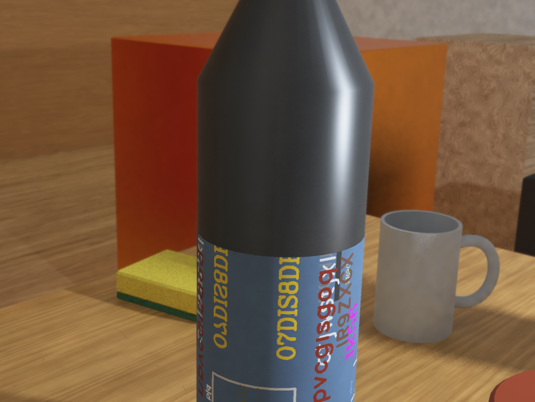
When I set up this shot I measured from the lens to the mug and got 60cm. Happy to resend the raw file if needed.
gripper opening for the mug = 10.1cm
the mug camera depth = 60cm
